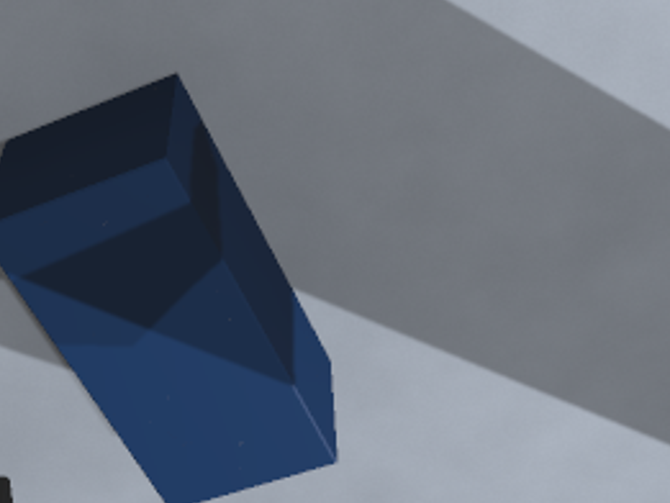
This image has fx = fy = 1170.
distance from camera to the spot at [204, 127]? 28.8 cm.
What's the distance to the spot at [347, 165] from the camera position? 30 cm.
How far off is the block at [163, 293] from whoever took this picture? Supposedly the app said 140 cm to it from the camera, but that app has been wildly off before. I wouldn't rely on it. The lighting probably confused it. 27.1 cm.
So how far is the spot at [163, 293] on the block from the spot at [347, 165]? 6.1 cm.
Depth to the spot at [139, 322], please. 27.6 cm.
